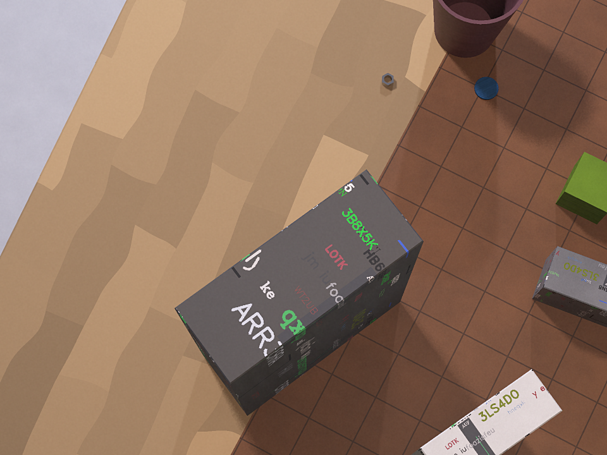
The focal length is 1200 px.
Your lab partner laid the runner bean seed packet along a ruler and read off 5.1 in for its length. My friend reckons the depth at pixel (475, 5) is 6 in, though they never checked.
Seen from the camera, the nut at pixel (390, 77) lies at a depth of 40 in.
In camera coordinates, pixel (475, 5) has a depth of 40 in.
